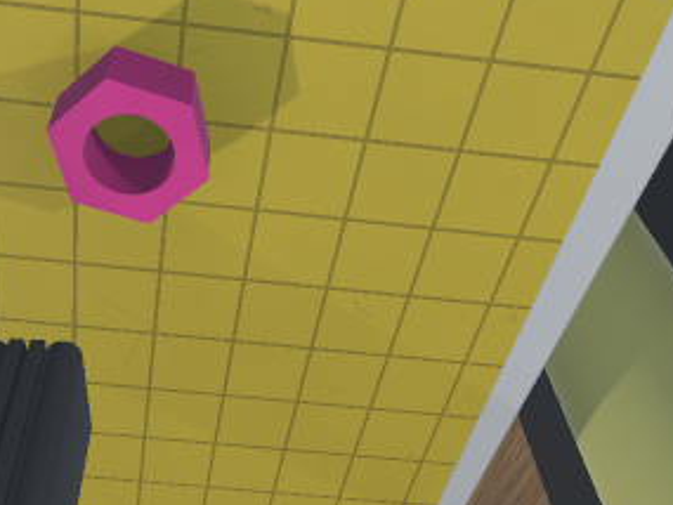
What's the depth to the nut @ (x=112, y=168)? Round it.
9 inches.
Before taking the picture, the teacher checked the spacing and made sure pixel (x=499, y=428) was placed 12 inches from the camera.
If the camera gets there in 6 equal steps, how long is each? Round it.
2 inches.
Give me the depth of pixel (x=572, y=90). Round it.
9 inches.
